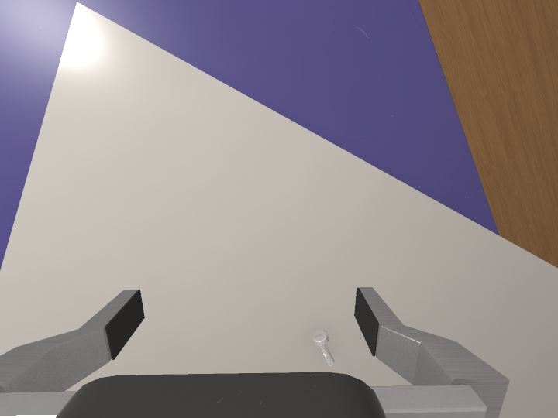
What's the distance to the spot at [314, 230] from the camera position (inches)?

About 9.3 in.

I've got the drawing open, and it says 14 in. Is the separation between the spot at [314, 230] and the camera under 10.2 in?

No.

